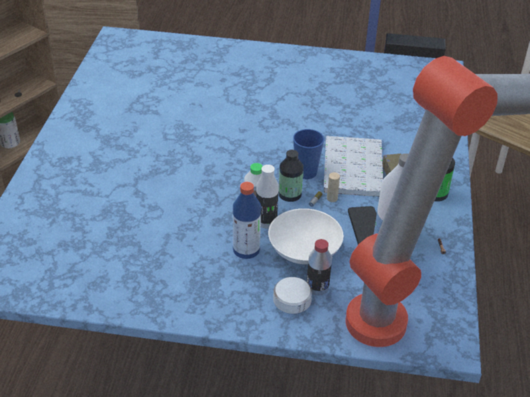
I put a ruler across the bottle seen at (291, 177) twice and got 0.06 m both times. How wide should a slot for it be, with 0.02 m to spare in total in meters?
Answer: 0.08 m.
